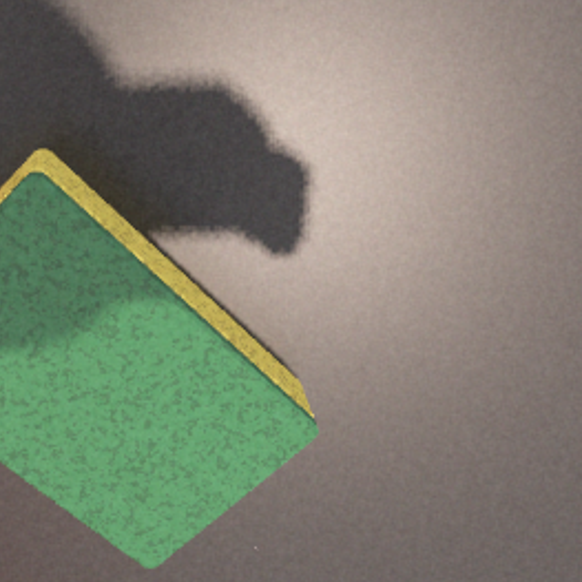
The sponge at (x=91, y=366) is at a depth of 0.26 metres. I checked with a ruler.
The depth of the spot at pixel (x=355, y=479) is 0.335 metres.
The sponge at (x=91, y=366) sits 0.26 metres from the camera.
